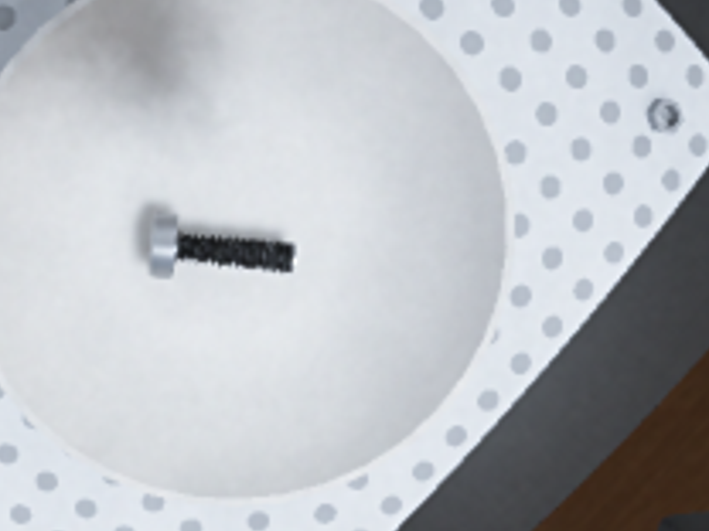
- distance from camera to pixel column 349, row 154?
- 29.5cm
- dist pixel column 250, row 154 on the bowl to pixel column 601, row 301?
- 15.1cm
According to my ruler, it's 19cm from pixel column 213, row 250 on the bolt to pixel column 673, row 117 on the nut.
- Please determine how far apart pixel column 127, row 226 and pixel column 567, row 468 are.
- 20.9cm
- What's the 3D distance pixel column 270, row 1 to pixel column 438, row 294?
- 11.5cm
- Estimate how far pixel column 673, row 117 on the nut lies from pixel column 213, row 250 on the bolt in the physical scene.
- 19cm
